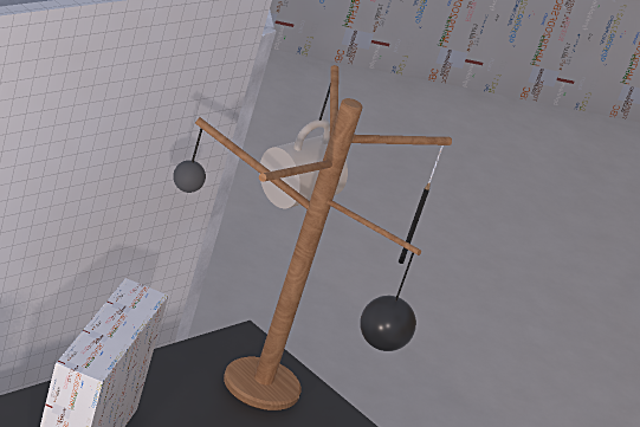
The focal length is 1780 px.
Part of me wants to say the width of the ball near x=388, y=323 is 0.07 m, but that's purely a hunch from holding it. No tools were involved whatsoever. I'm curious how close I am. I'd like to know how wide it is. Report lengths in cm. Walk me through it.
Depth ≈ 208.5 cm
Opposite edges: (360, 323), (415, 323)
Size in the image = 415 - 360 = 55 px
Physical size = depth × size in the image / focal length = 208.5 × 55 / 1780 = 6.4 cm
